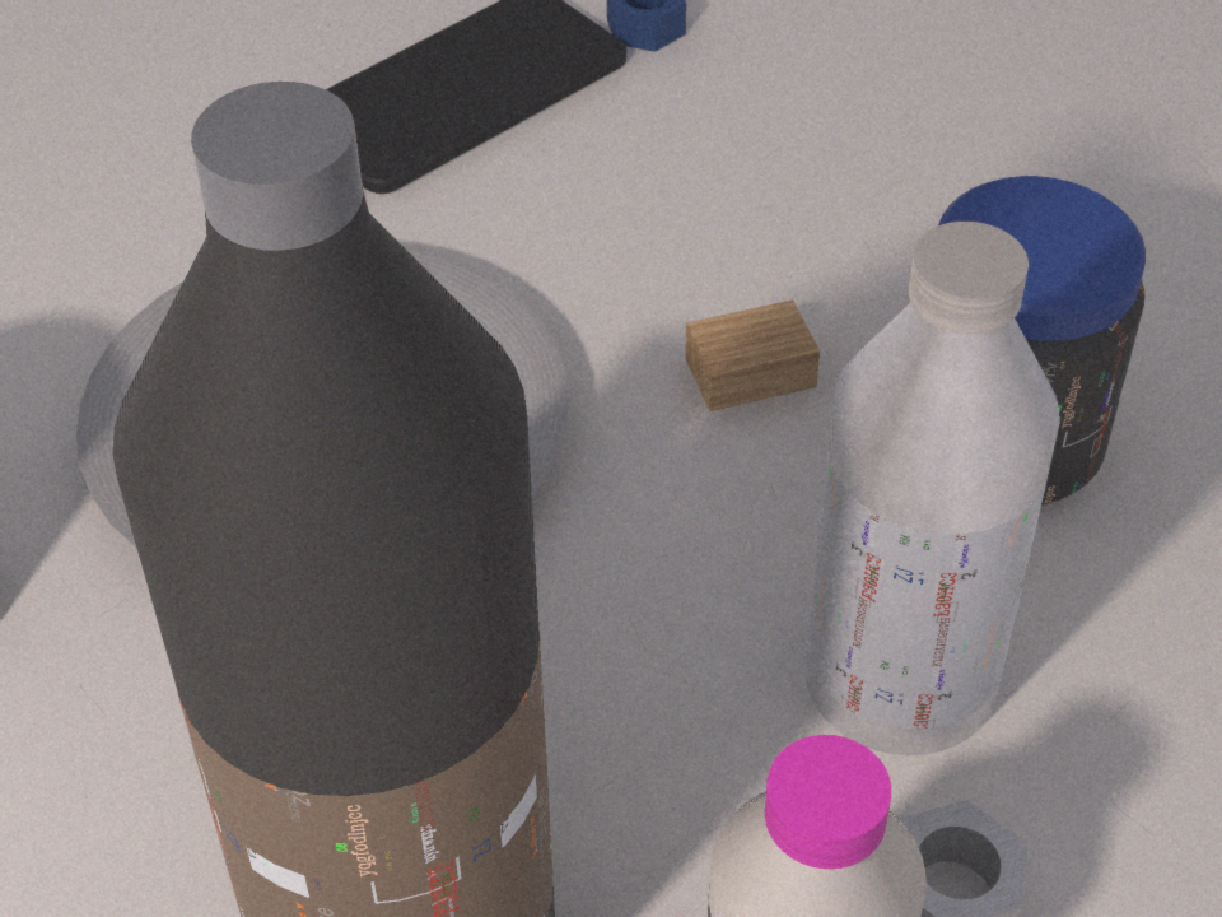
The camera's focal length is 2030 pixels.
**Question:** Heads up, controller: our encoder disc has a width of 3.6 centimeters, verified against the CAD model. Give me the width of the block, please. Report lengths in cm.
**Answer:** 4.7 centimeters

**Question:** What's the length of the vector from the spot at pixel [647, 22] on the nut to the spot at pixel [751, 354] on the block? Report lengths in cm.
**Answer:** 21.2 centimeters

